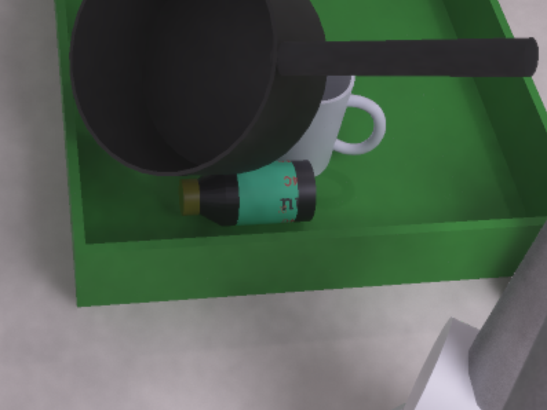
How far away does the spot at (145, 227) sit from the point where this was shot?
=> 782 millimeters
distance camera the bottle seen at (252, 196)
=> 762 millimeters
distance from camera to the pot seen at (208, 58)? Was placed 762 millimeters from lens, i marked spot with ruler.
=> 762 millimeters
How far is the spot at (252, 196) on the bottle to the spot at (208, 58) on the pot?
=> 114 millimeters
